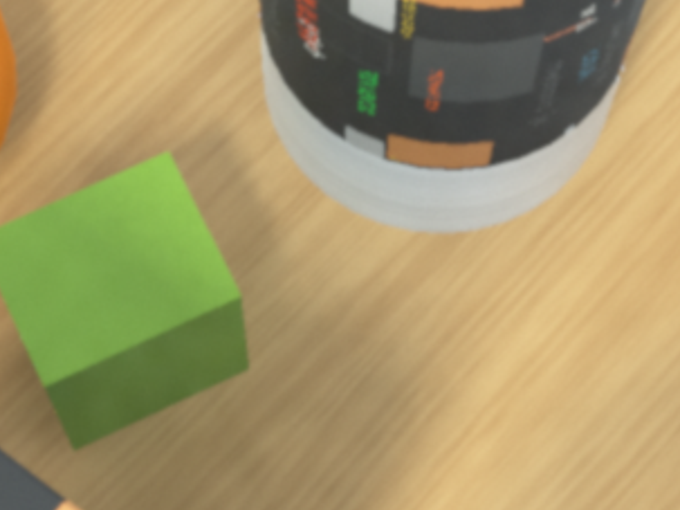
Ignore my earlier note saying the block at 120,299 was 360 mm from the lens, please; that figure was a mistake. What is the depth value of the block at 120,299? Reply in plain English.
The depth of the block at 120,299 is 426 mm.
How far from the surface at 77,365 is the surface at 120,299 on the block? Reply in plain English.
The segment joining the surface at 120,299 on the block and the surface at 77,365 has a length of 17 mm.
